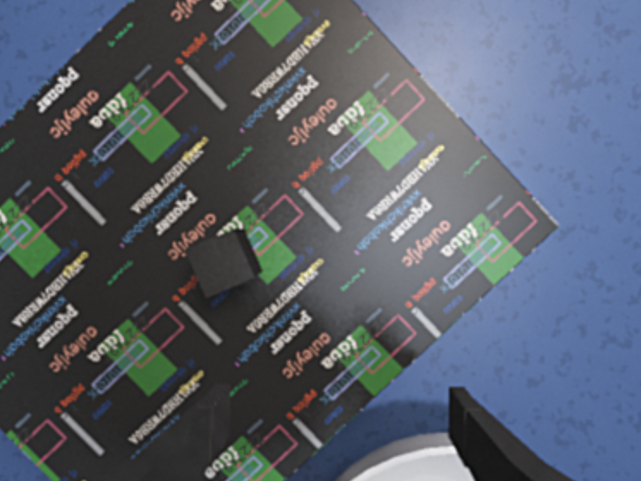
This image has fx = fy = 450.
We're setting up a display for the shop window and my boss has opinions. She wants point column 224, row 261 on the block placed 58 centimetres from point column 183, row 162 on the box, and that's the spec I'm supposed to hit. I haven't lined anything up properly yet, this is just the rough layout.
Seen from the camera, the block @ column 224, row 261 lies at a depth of 17.8 centimetres.
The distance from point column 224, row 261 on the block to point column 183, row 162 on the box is 5.1 centimetres.
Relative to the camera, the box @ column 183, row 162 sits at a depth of 19.8 centimetres.
